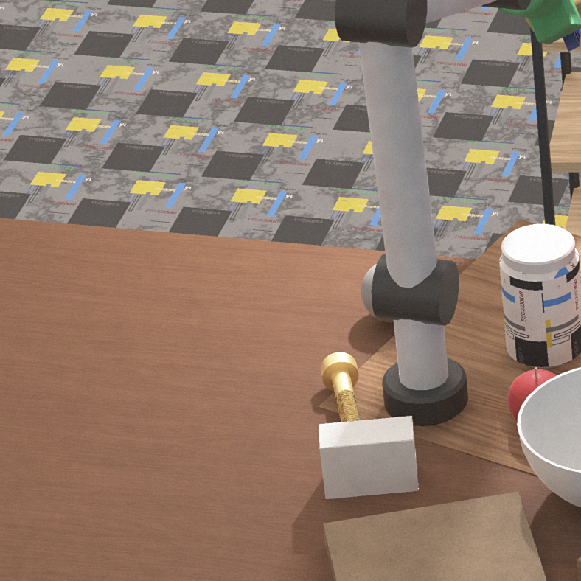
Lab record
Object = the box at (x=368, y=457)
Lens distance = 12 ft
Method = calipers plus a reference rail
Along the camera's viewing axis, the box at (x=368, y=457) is 12 ft out.
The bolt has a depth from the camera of 12 ft.
